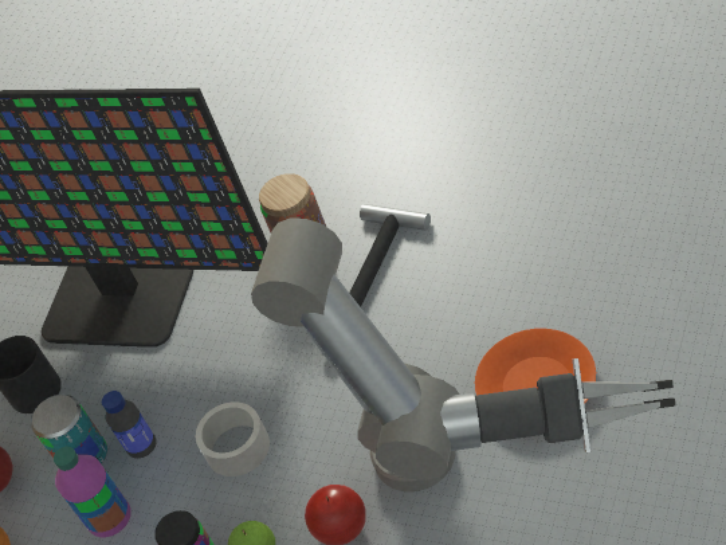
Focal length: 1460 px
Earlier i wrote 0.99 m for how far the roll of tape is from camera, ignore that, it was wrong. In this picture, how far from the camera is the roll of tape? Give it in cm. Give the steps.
True size: about 9.1 cm
Edge pixels: (203, 454), (262, 424)
Size in pixels = sqrt((262 - 203)^2 + (454 - 424)^2) = 66 px
Distance from the camera = focal length * true size / size in pixels = 1460 * 9.1 / 66 = 201.3 cm
